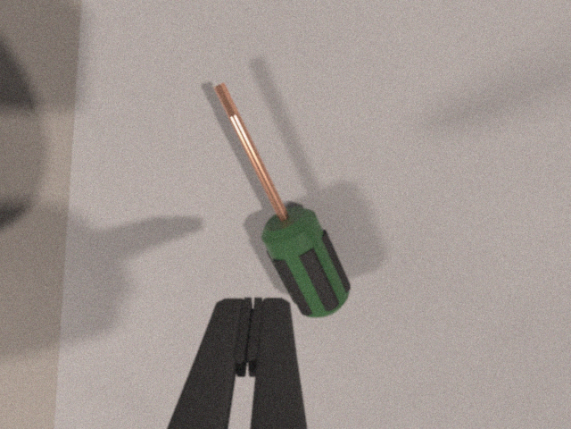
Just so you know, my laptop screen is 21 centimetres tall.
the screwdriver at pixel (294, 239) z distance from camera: 13 centimetres
